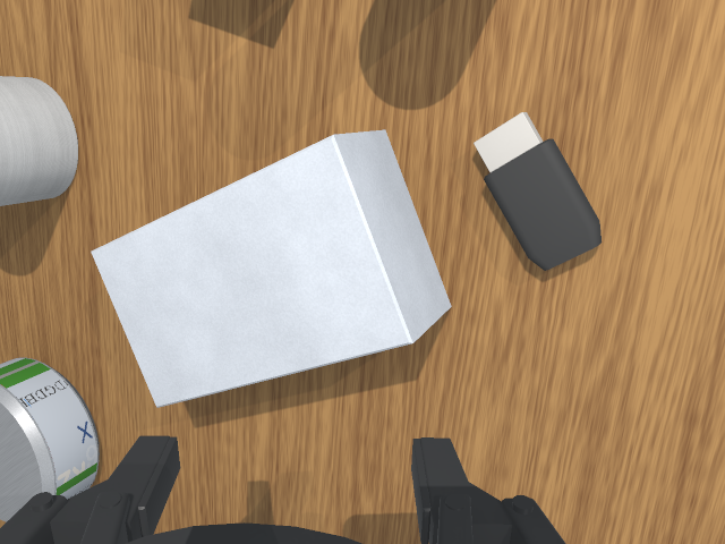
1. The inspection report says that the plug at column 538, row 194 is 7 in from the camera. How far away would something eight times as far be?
56 in
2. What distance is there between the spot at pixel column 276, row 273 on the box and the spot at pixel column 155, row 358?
~2.7 in
